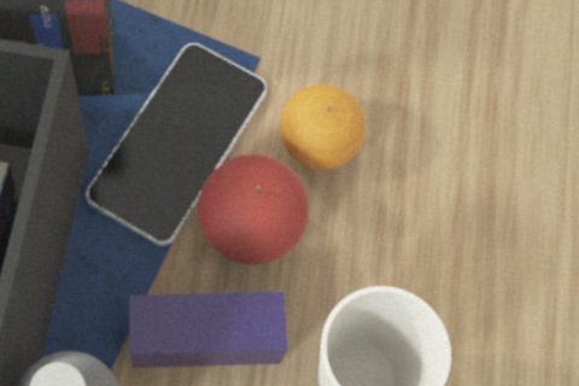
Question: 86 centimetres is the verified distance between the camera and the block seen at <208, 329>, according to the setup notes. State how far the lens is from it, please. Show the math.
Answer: Depth = 86.0 cm (from the question)
Answer: 86.0 cm
